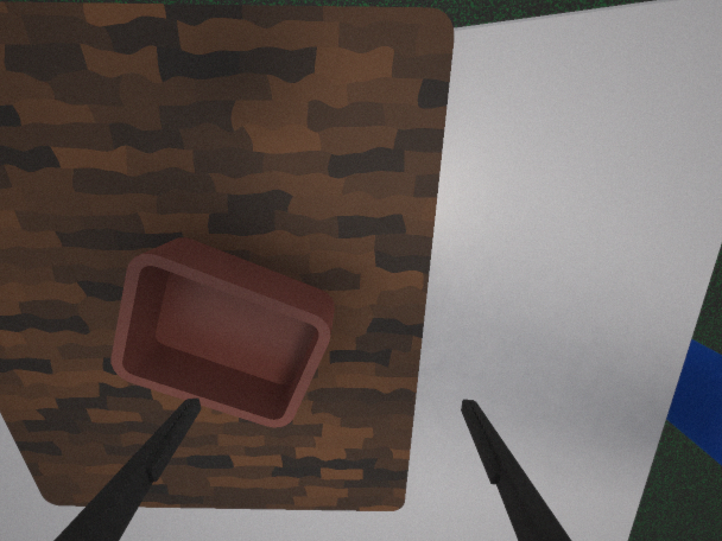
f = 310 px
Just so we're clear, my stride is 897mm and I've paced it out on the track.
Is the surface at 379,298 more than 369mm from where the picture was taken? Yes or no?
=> No.
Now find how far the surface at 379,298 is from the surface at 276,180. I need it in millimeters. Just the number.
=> 112
